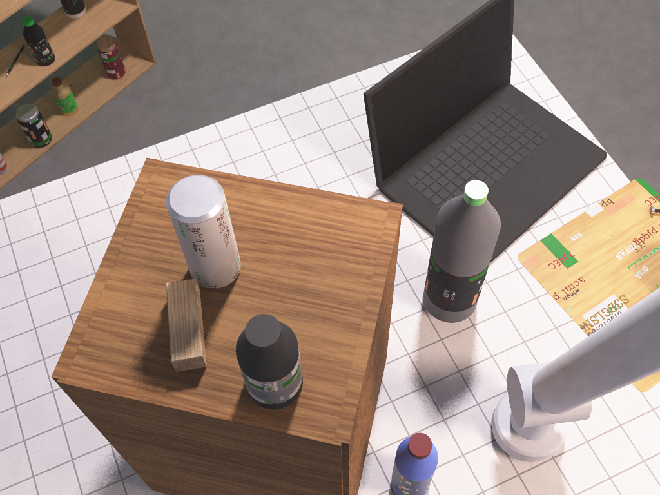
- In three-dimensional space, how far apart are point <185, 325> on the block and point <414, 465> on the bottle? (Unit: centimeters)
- 40.1 cm.
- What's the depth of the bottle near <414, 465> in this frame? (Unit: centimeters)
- 100.7 cm.
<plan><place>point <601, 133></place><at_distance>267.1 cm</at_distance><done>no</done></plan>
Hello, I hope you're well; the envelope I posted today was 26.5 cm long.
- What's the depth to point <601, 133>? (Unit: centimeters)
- 257.5 cm.
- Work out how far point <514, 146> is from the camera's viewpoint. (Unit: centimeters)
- 142.7 cm.
